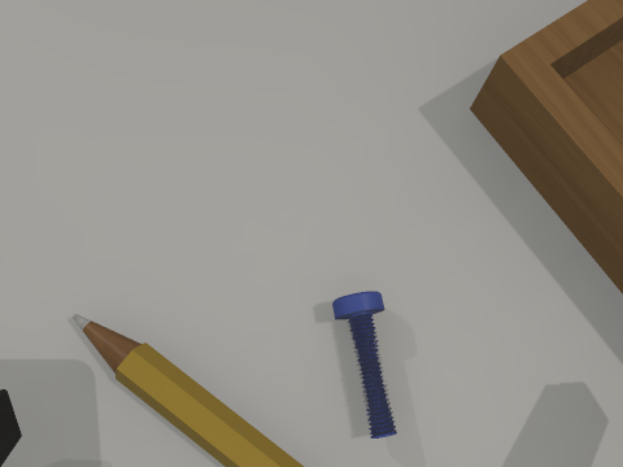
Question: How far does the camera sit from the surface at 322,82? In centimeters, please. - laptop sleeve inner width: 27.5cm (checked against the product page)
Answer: approximately 12.2cm

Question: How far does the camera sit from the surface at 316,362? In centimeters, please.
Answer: approximately 10.6cm

